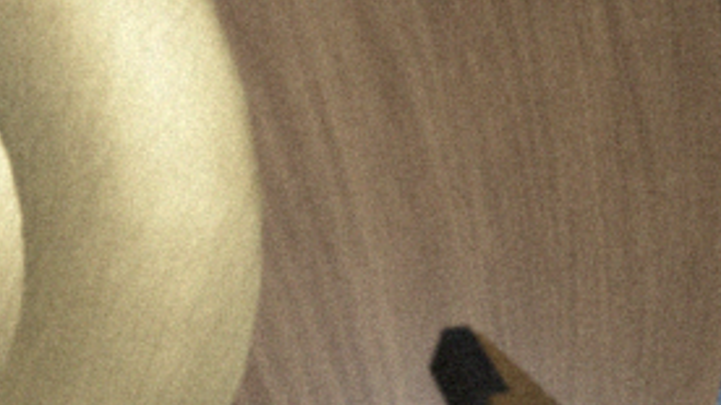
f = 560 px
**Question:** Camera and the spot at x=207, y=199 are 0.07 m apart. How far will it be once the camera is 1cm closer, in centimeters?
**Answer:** 6

